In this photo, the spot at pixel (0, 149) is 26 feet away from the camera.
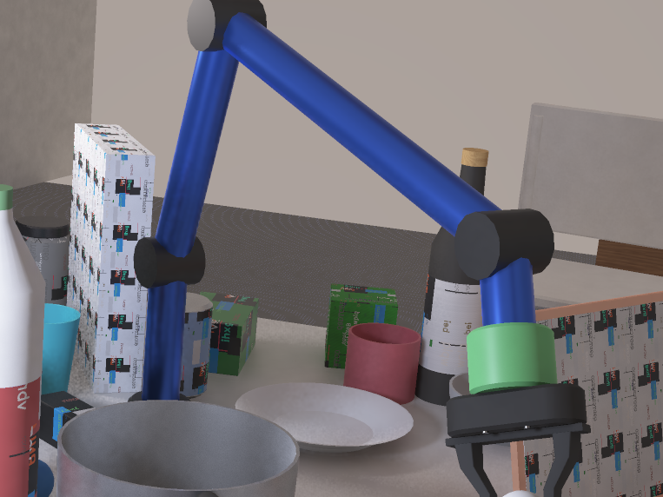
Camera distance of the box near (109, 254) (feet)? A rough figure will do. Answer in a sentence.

That's 7 feet.

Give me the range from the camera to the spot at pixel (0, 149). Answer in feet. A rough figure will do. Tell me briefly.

Depth: 26 feet.

